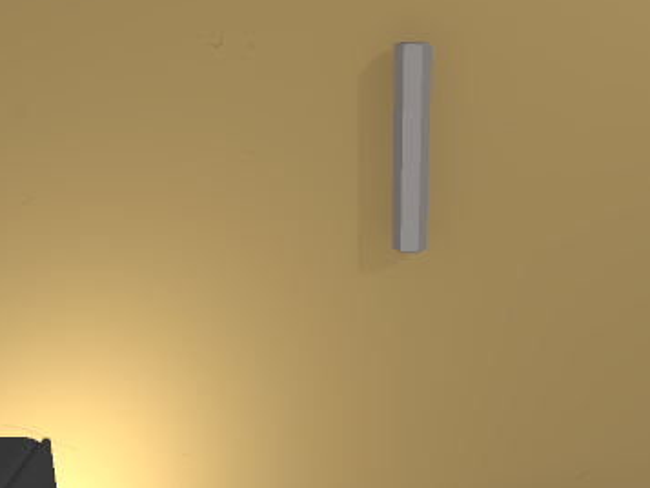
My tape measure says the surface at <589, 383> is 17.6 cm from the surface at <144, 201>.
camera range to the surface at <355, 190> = 31.7 cm
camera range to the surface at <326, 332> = 33.3 cm
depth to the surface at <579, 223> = 31.4 cm
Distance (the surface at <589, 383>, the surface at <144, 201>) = 17.6 cm
